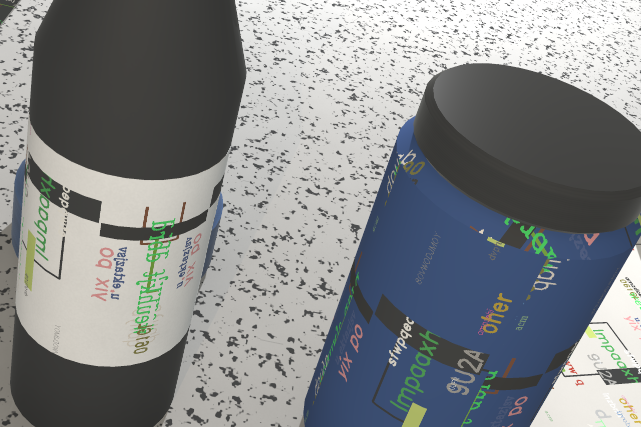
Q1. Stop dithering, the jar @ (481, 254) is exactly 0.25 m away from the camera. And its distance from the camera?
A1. 0.25 m.

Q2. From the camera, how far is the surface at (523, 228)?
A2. 0.247 m.

